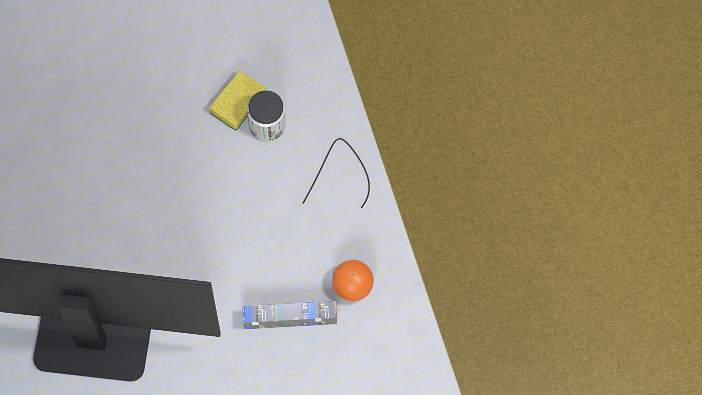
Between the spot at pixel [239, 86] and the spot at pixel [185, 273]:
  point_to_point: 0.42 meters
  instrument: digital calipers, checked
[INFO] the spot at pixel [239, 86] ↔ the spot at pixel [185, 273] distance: 0.42 meters.
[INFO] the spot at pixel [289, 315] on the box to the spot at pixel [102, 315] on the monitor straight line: 0.38 meters.
